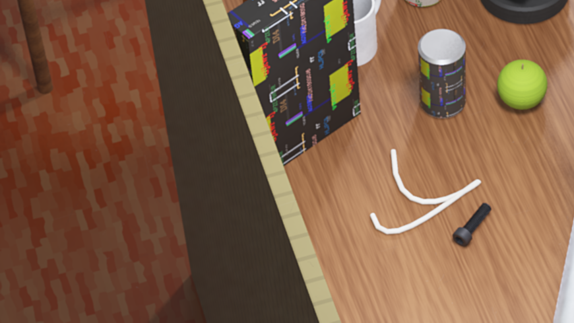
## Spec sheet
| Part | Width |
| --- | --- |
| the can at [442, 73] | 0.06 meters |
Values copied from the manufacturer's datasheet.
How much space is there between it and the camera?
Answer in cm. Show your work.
Physical span = 6.0 cm (from the question)
Edge pixels: (419, 73), (465, 73)
Apparent span = 465 - 419 = 46 px
Focal length ≈ 2180 px
Depth = focal length × physical span / apparent span = 2180 × 6.0 / 46 = 284.3 cm
